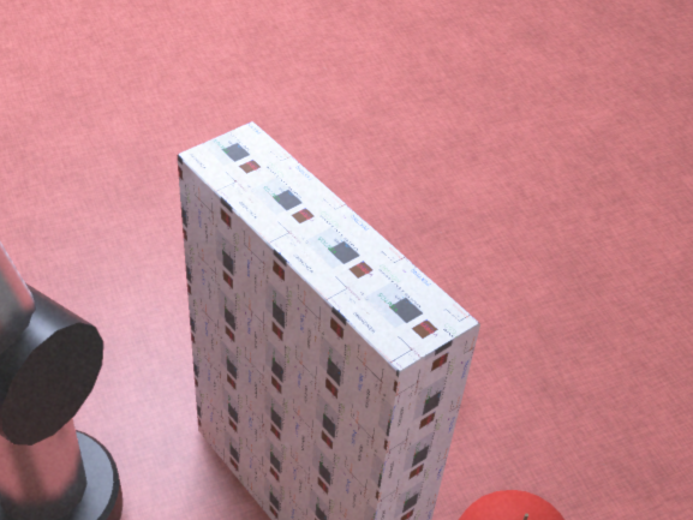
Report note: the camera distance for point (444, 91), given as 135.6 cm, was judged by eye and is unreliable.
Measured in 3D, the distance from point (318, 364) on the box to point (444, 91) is 62.8 cm.
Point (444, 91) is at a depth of 113.2 cm.
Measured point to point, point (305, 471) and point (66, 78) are 63.1 cm apart.
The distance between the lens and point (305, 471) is 65 cm.
